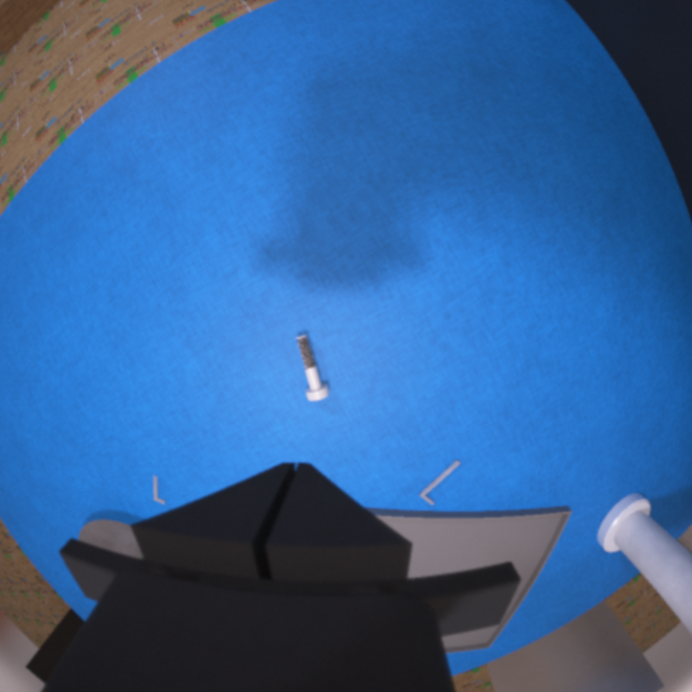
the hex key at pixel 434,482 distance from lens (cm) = 30
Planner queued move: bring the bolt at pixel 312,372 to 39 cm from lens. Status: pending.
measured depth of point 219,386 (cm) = 29
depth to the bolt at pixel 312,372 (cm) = 27
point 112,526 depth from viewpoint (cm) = 30
